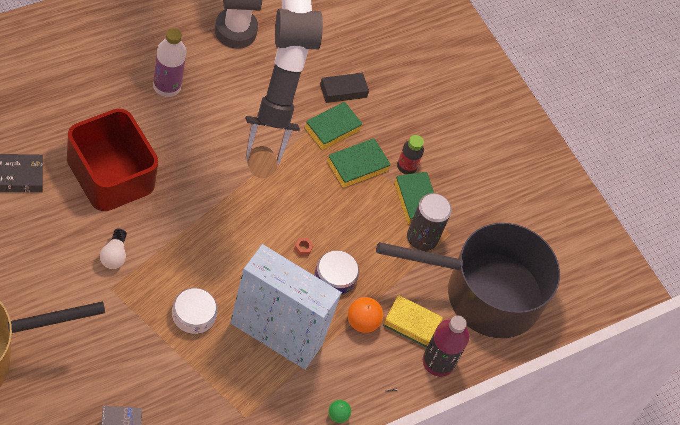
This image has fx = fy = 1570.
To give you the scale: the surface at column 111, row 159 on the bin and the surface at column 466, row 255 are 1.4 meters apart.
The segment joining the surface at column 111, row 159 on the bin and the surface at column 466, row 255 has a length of 1.4 meters.
